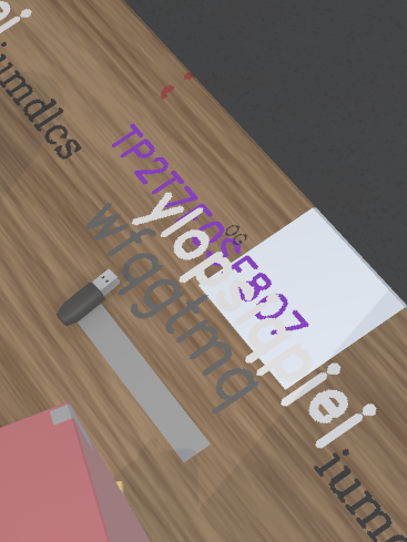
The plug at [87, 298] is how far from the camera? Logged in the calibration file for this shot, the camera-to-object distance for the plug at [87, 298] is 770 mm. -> 770 mm
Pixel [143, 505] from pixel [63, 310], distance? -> roughly 93 mm
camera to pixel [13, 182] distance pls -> roughly 824 mm
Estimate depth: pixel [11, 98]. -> roughly 852 mm
